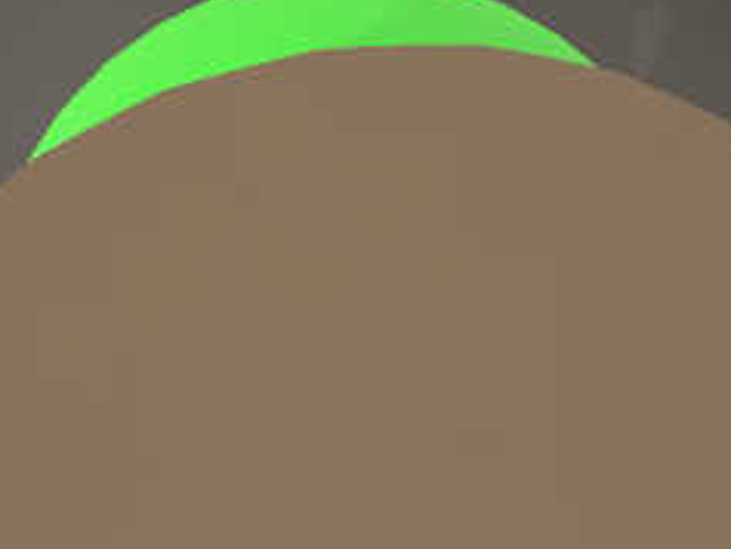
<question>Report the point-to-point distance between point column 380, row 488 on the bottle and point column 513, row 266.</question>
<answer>0.4 cm</answer>
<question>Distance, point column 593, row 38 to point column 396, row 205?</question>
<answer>15.6 cm</answer>
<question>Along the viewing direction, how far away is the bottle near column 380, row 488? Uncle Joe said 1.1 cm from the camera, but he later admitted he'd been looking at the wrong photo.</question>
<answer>1.2 cm</answer>
